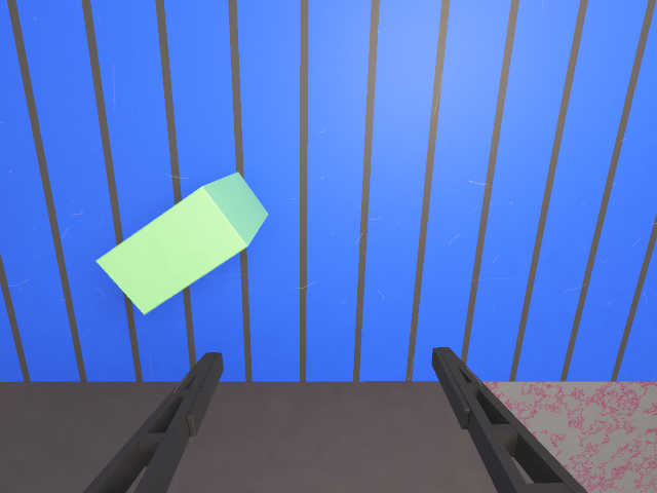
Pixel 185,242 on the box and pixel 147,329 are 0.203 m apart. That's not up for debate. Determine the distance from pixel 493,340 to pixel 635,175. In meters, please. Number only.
0.226
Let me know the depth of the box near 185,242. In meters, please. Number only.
0.255
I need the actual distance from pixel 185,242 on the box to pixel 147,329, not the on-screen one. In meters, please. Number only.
0.203
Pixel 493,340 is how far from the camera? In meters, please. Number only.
0.423
